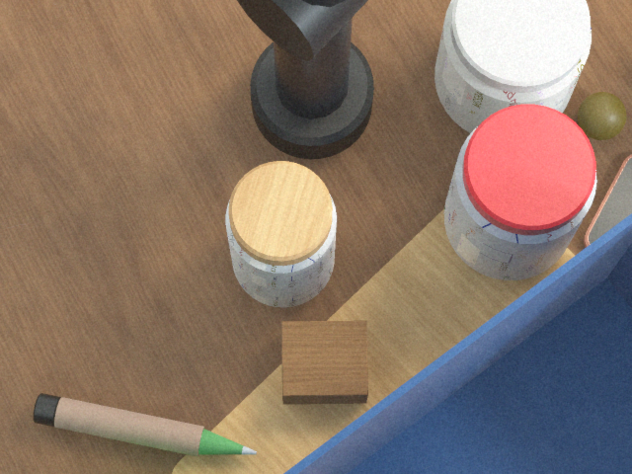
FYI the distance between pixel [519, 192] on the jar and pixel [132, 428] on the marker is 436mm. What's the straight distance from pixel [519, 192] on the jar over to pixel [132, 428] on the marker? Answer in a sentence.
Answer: I'll go with the given 436mm.
